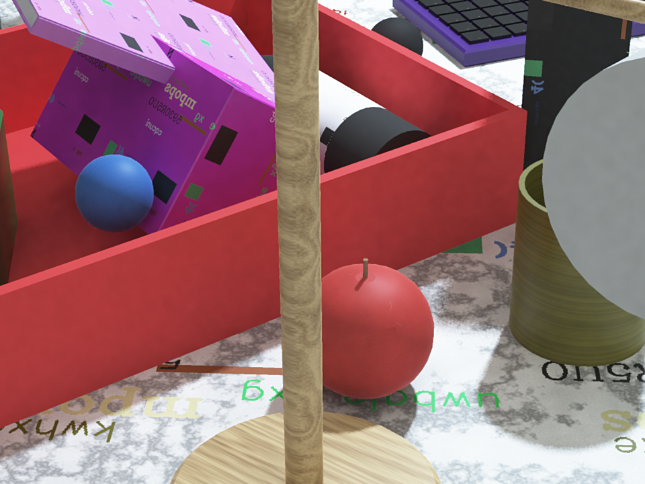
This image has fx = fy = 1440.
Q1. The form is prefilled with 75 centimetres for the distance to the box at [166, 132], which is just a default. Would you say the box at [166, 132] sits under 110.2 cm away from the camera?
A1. Yes

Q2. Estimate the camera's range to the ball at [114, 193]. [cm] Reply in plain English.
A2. Close to 77 cm.

